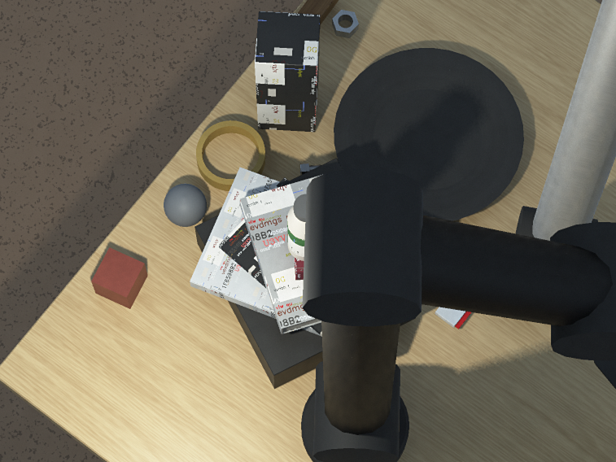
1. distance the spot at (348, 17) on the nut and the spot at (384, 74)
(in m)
about 0.1 meters
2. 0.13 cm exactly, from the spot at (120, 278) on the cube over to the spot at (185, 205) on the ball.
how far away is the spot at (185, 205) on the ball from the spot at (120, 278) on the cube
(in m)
Roughly 0.13 meters. The 0.13 cm figure must have the wrong number or unit.
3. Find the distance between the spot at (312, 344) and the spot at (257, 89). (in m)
about 0.33 meters
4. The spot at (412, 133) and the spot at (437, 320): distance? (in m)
about 0.26 meters
